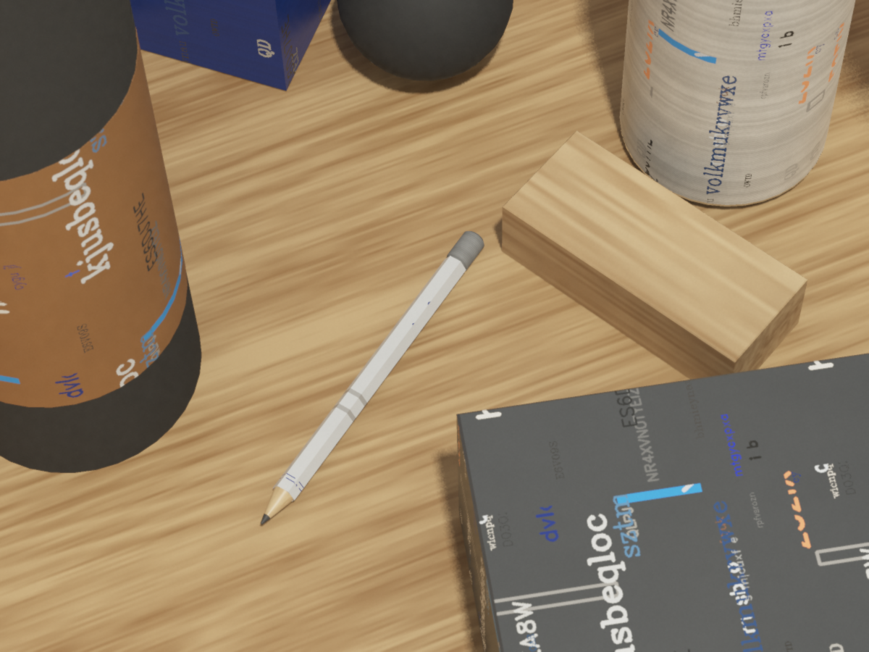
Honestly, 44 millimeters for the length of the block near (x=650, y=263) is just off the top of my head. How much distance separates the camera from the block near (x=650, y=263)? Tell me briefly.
Depth: 694 millimeters.
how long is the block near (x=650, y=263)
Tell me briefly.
90 millimeters, roughly.
